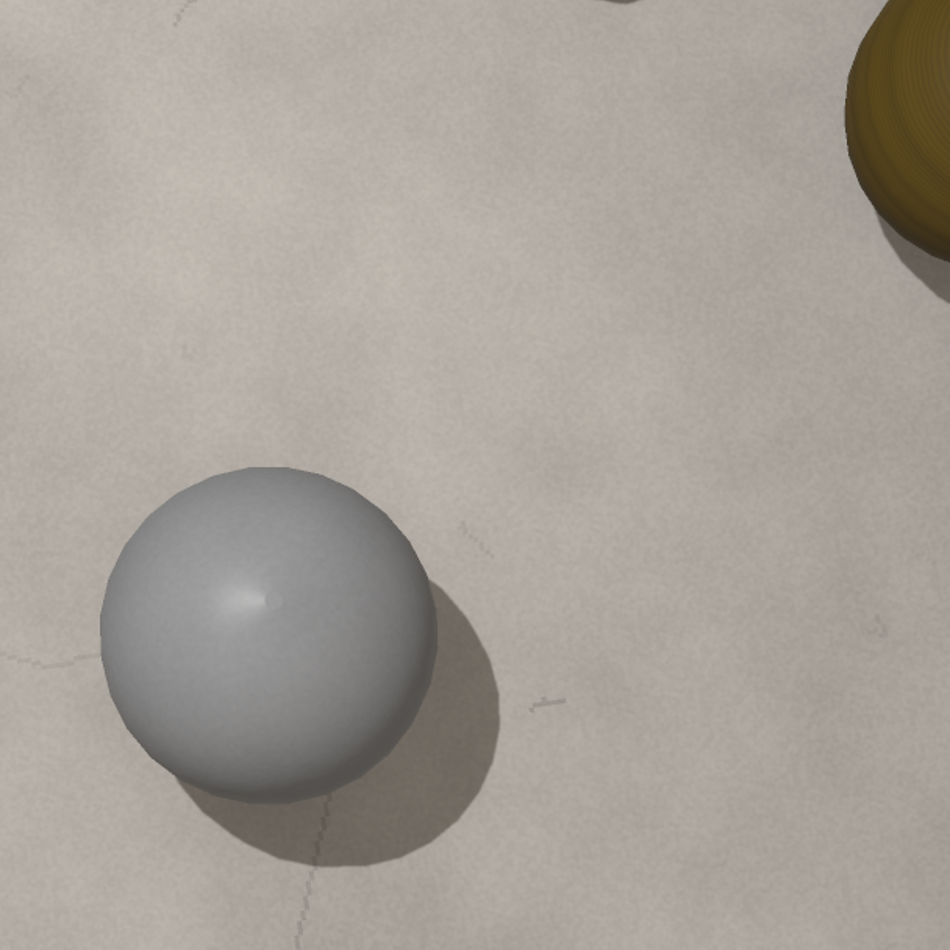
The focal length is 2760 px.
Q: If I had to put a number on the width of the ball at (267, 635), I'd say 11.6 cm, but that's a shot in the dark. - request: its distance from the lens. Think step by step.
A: Actual size ~ 4.2 cm
Endpoints: (100, 635), (436, 635)
Size in the image = 436 - 100 = 336 px
Depth = focal length * actual size / size in the image = 2760 * 4.2 / 336 = 34.5 cm
